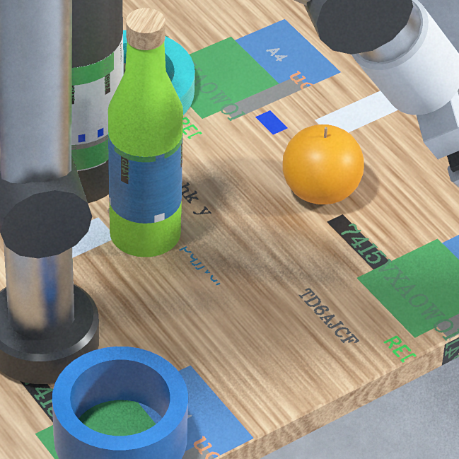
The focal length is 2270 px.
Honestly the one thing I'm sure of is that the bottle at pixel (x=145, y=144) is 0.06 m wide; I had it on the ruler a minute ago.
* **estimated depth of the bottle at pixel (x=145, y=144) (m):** 1.82
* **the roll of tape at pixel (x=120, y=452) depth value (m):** 1.7
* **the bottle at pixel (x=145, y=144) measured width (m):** 0.06
